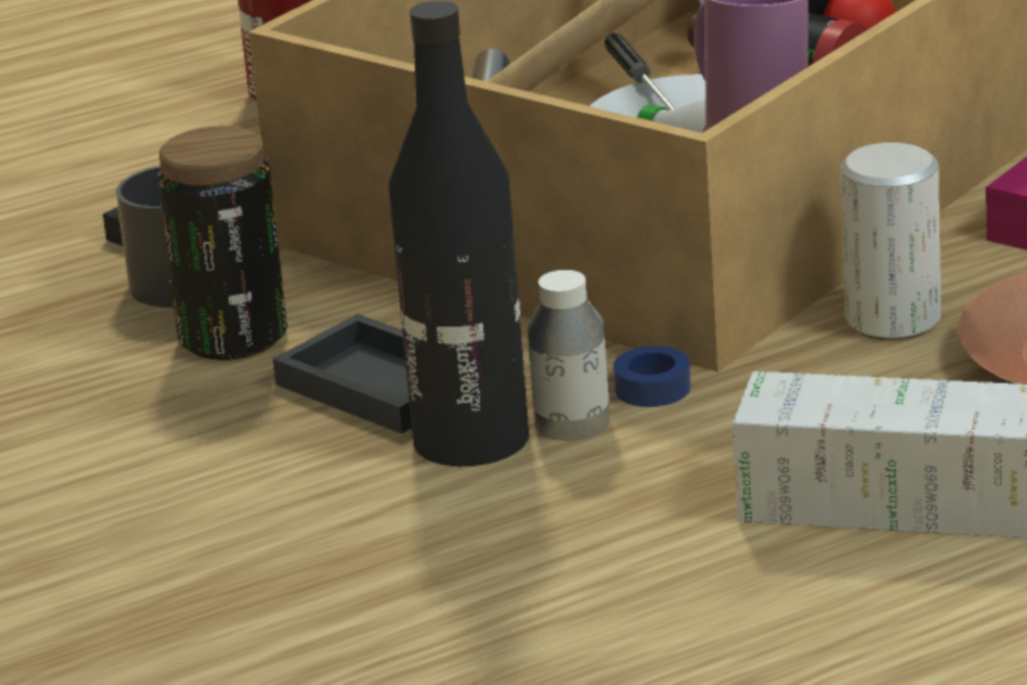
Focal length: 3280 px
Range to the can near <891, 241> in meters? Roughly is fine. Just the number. 2.2
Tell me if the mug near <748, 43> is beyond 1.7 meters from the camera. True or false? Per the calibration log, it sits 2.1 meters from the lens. true
